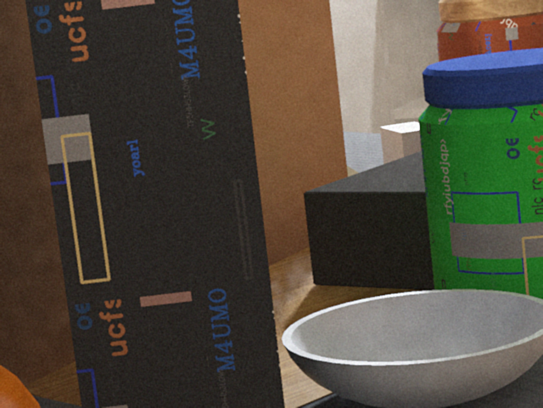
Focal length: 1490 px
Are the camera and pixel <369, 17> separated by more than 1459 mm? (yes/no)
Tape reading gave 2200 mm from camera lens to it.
yes

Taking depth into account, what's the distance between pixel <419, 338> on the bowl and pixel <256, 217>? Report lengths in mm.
158

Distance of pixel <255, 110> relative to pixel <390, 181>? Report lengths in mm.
100

